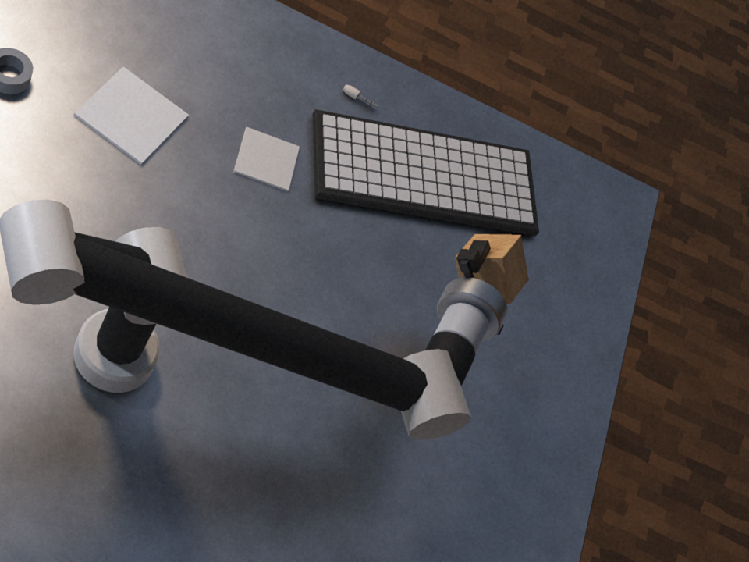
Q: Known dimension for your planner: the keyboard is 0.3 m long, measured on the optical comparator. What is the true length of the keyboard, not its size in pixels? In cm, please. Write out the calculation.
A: True size = 30.0 cm (as stated)
No estimate is needed, so the answer is 30.0 cm.
